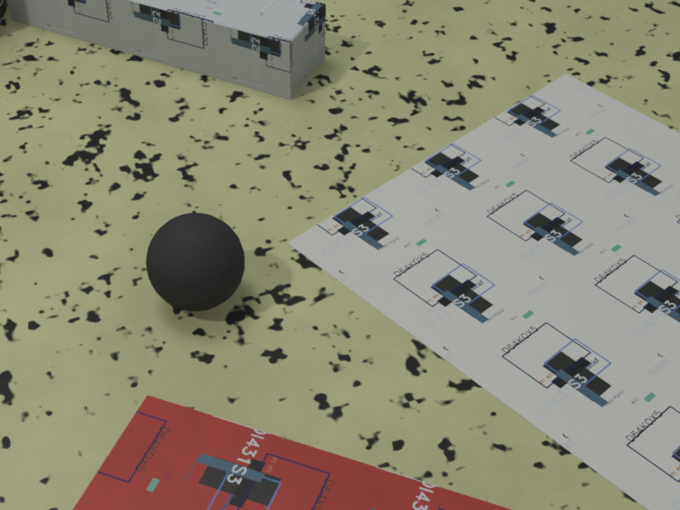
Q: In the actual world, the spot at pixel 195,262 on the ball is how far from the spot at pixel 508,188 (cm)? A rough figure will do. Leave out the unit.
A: 18
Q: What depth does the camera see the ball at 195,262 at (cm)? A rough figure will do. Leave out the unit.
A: 49
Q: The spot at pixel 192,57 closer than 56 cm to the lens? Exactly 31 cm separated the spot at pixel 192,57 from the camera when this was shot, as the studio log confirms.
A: Yes
